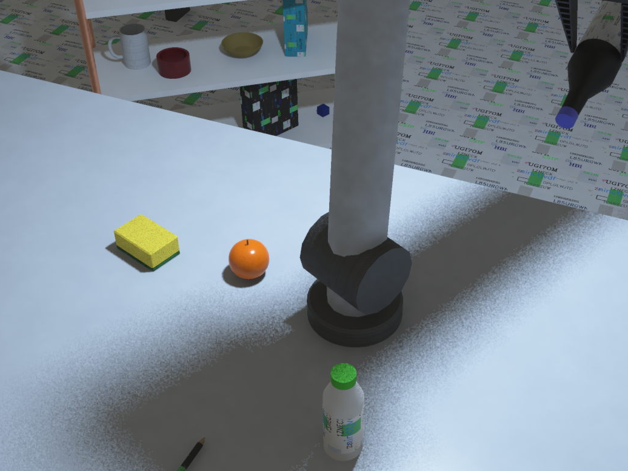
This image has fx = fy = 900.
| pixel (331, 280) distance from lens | 1.212 m |
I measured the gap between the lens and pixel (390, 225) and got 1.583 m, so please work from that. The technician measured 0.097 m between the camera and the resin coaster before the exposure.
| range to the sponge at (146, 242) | 1.5 m |
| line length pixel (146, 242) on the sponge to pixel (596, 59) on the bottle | 0.807 m |
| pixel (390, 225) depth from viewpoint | 1.583 m |
